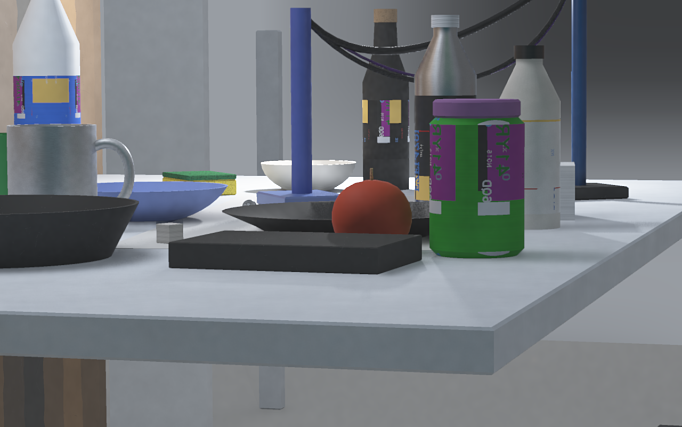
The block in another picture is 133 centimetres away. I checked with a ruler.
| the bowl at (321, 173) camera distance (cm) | 244 |
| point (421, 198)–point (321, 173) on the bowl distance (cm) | 38 |
